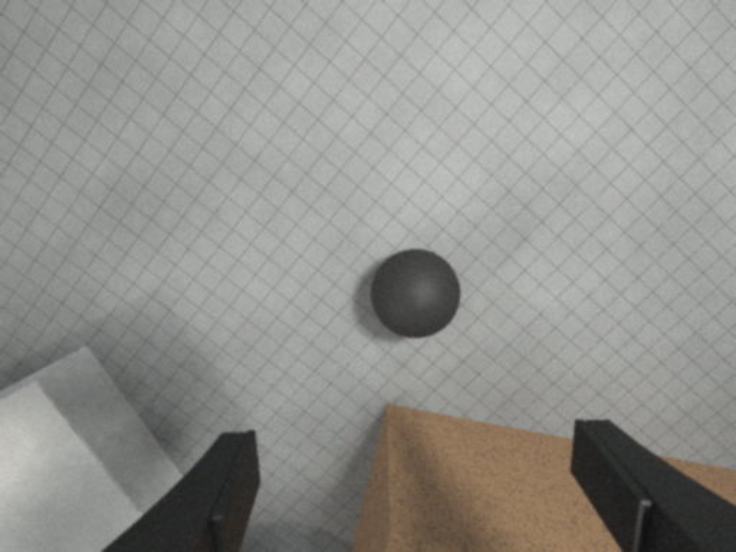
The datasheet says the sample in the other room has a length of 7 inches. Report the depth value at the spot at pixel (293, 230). 8.6 inches
